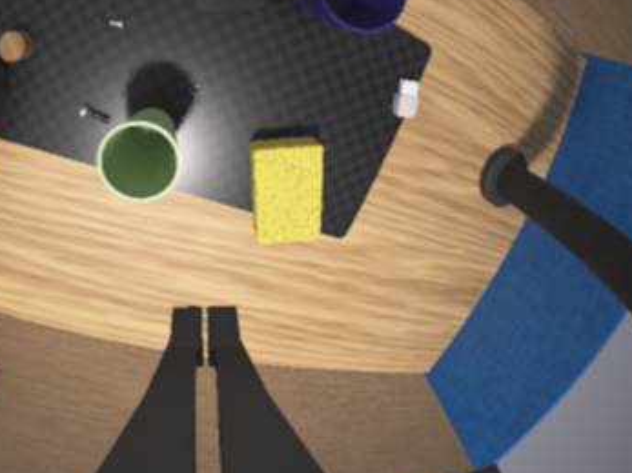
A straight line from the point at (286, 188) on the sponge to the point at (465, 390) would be 51 cm long.
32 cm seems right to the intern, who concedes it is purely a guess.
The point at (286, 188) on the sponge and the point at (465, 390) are 51 cm apart.
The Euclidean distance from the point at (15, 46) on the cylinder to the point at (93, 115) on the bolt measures 11 cm.
